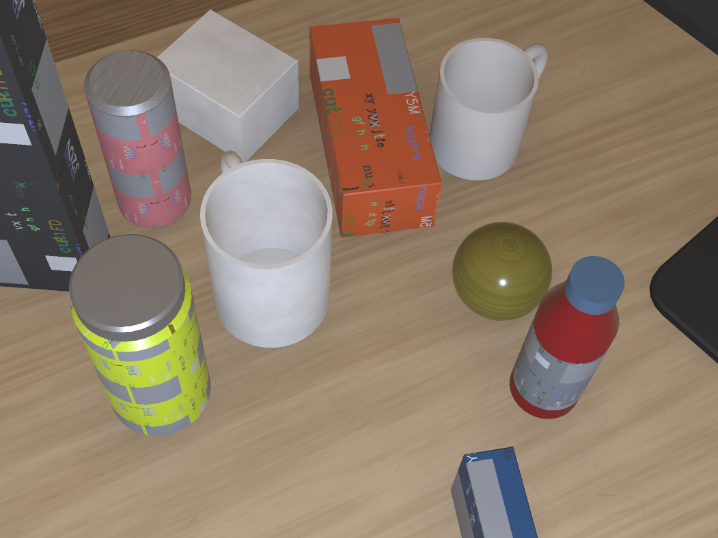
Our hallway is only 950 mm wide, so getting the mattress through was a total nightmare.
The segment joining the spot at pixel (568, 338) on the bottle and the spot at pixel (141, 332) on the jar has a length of 237 mm.
